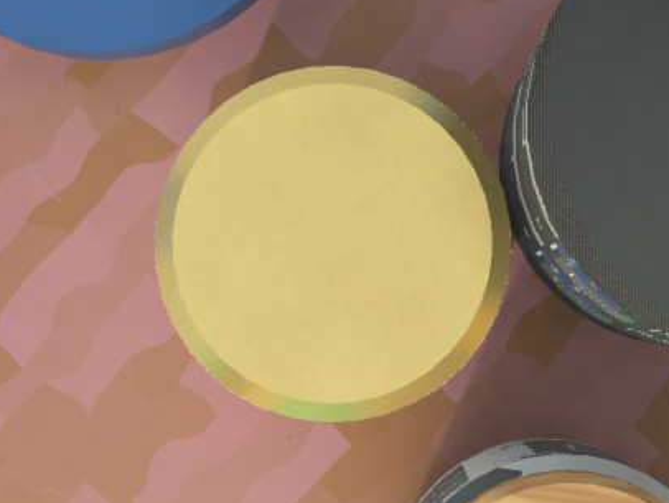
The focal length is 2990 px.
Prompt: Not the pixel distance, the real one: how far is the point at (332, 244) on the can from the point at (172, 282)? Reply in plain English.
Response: Close to 34 millimeters.

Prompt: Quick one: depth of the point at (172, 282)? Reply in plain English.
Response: Looks like 618 millimeters.

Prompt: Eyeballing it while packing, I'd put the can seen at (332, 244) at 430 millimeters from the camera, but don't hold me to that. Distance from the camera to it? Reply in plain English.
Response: 616 millimeters.

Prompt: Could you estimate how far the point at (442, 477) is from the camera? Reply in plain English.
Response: Looks like 716 millimeters.

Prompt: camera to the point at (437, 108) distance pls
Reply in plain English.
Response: That's 619 millimeters.

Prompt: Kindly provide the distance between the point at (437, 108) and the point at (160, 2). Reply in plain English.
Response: I get 110 millimeters.

